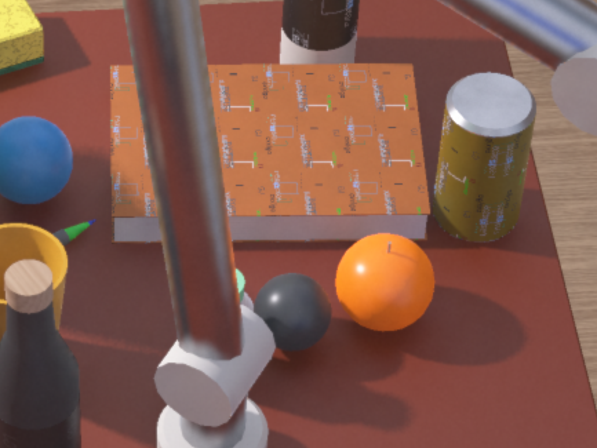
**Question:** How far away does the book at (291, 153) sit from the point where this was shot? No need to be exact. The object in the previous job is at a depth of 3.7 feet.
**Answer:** 6 feet

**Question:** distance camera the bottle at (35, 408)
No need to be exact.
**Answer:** 5 feet

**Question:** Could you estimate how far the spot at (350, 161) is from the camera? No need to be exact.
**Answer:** 6 feet

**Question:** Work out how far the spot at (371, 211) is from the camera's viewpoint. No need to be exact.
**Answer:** 6 feet

